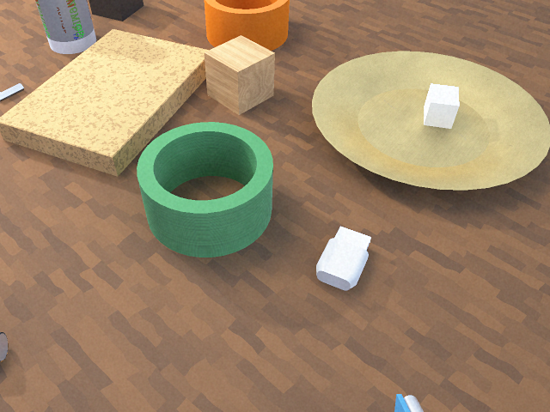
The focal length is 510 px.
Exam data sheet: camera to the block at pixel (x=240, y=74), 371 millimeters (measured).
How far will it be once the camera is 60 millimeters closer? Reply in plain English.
Going by the figure you gave, it's 311 millimeters.
